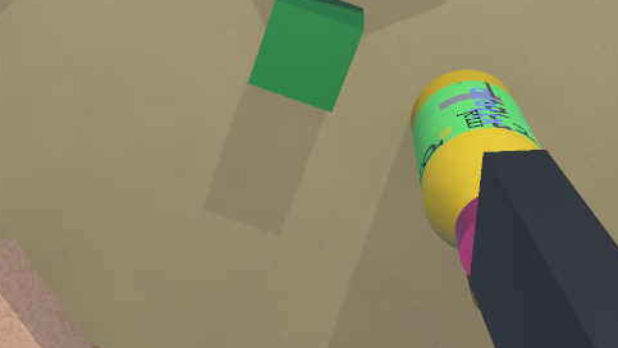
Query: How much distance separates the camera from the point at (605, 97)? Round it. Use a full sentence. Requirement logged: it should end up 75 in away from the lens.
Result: The camera sees the point at (605, 97) at a depth of 13 in.
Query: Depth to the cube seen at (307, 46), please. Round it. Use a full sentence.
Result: The camera sees the cube seen at (307, 46) at a depth of 11 in.
